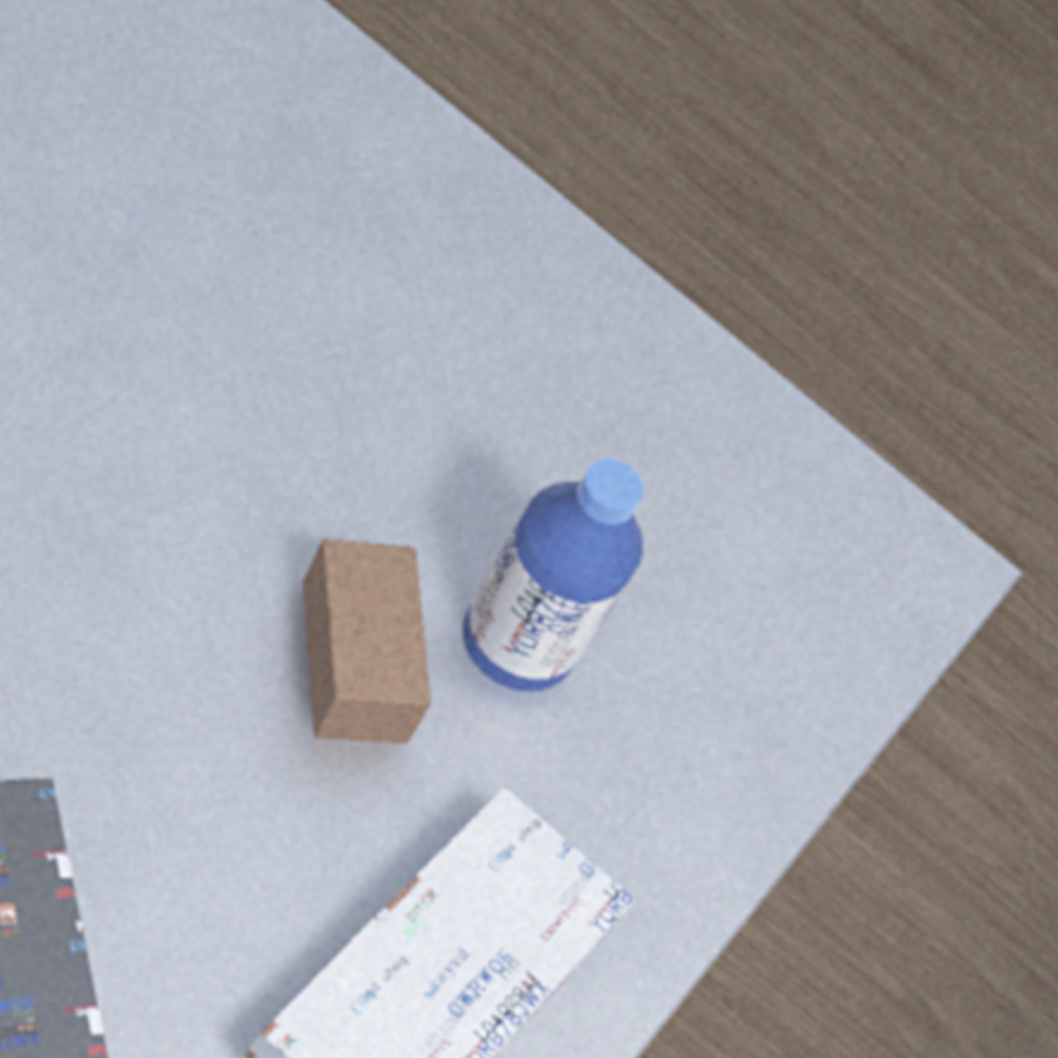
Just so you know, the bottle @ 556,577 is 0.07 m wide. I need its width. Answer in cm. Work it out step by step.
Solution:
Physical size ≈ 7.0 cm (from the question)
Answer: 7.0 cm
